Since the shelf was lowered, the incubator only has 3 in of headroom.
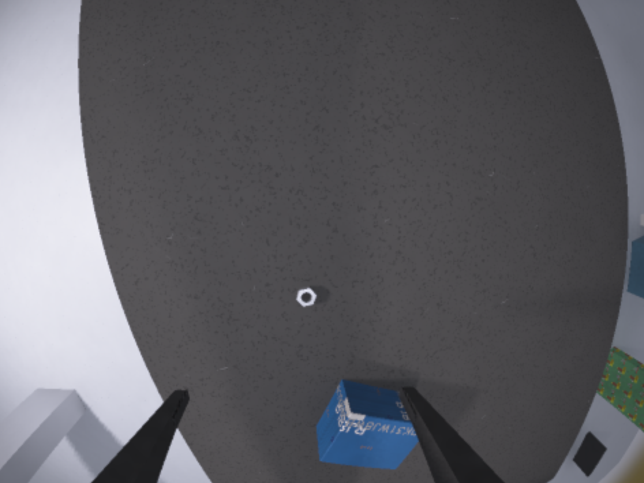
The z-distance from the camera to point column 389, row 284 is 8.7 in.
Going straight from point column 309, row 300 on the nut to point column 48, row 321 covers 49.2 in.
